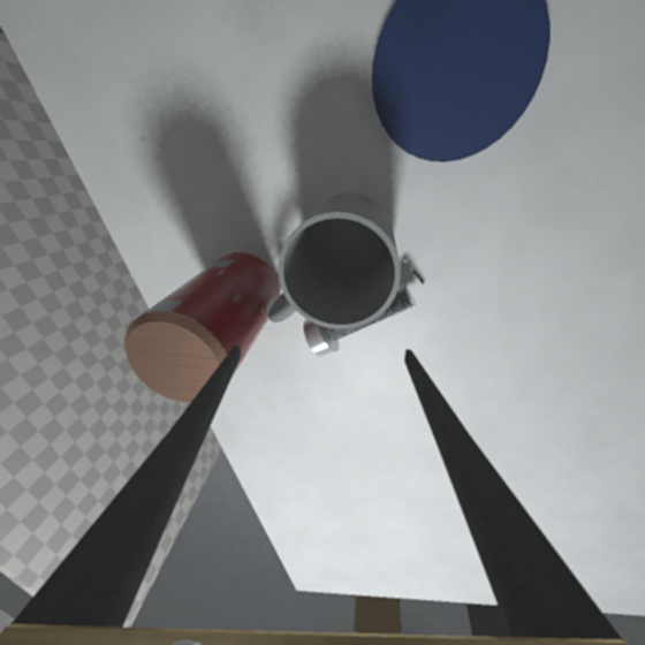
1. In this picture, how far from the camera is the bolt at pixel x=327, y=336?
0.272 m
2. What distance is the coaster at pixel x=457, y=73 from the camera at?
0.196 m
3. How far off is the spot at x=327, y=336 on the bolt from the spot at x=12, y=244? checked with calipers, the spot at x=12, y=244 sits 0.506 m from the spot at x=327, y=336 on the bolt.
0.506 m
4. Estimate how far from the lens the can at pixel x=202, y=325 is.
0.164 m
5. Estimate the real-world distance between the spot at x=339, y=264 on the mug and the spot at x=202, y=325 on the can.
0.121 m
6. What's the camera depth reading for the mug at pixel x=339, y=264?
0.248 m
